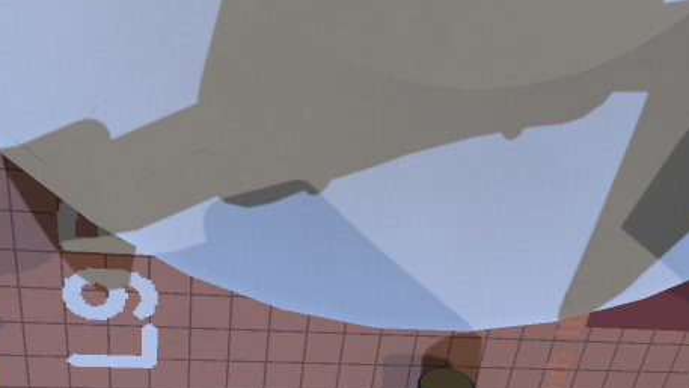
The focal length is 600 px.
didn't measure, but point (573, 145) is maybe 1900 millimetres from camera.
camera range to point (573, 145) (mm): 126
